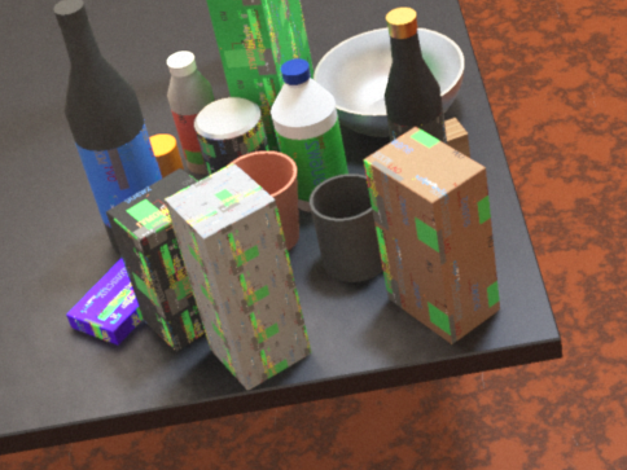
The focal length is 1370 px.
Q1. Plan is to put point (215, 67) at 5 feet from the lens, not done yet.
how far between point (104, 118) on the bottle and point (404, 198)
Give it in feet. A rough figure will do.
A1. Point (104, 118) on the bottle and point (404, 198) are 1 foot apart.

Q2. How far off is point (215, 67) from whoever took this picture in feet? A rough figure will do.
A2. The distance from the camera to point (215, 67) is 6 feet.

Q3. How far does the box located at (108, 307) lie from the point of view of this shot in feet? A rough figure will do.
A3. The range from the camera to the box located at (108, 307) is 5 feet.

